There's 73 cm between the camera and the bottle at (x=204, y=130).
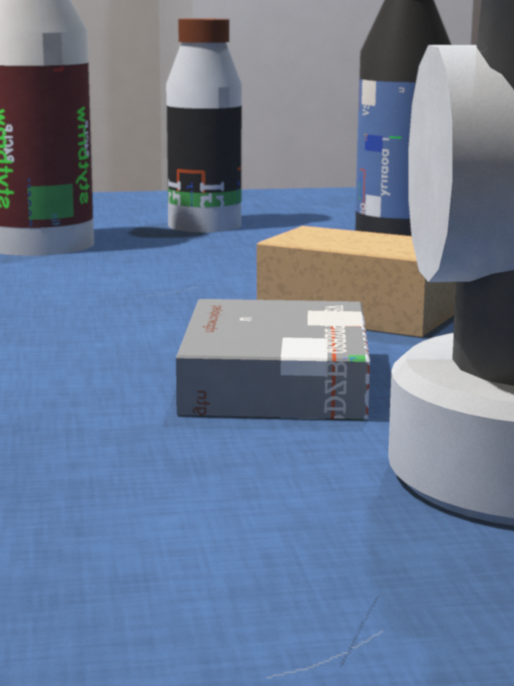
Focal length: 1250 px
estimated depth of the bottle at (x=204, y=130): 73 cm
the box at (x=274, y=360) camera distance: 42 cm
